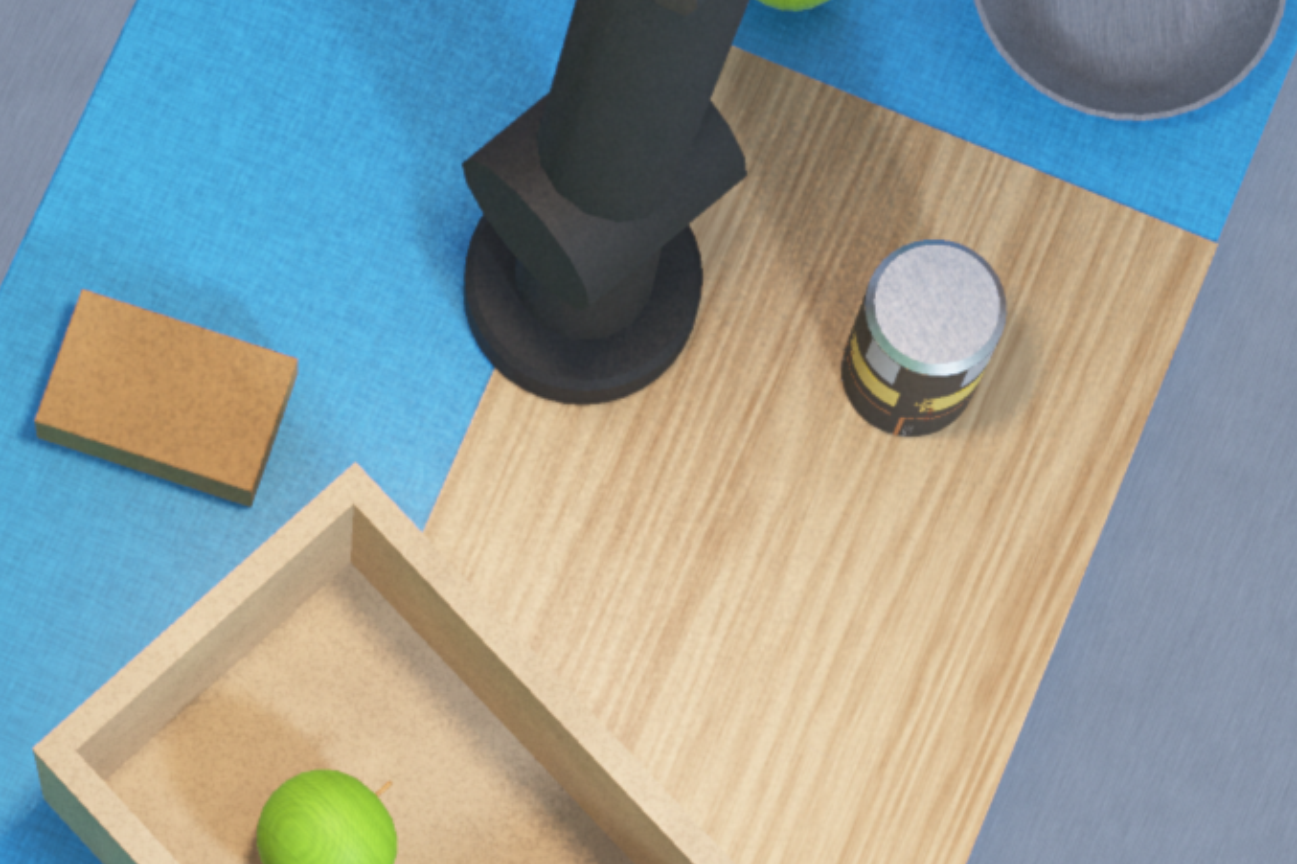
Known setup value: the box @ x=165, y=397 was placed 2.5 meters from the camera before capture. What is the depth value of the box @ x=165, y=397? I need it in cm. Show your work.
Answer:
Depth = 250.0 cm, as given
Answer: 250.0 cm
